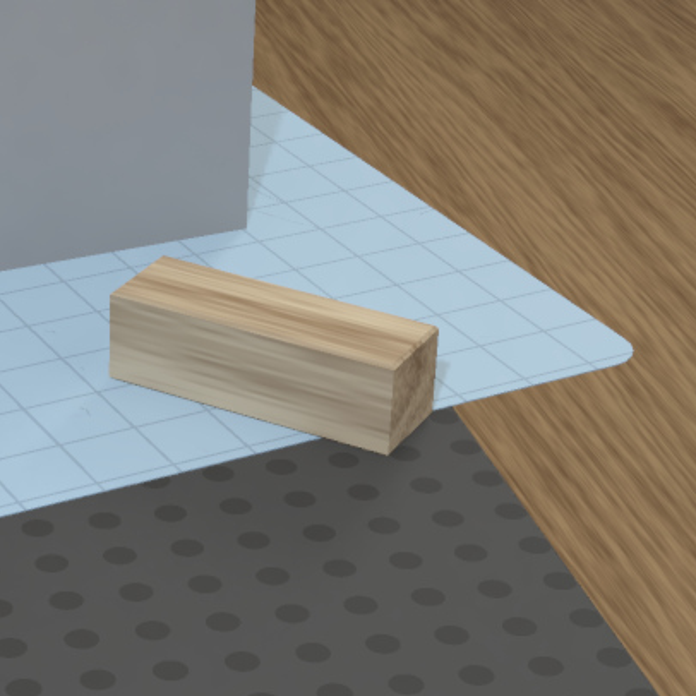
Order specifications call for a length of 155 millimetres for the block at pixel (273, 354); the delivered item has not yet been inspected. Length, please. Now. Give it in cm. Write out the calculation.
Depth ~ 72.1 cm
Opposite edges: (109, 311), (433, 396)
Size in the image = sqrt((433 - 109)**2 + (396 - 311)**2) = 335 px
Focal length ~ 2610 px
Actual size = depth * size in the image / focal length = 72.1 * 335 / 2610 = 9.3 cm
